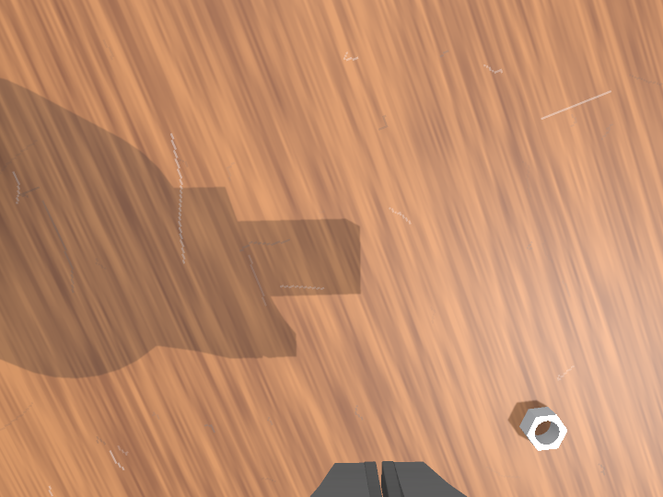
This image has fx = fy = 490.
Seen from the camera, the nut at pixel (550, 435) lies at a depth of 13.6 cm.
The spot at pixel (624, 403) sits 13.8 cm from the camera.
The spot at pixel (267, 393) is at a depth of 13.3 cm.
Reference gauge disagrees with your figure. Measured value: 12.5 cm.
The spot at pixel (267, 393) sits 12.5 cm from the camera.
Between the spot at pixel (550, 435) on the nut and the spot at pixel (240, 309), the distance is 8.6 cm.
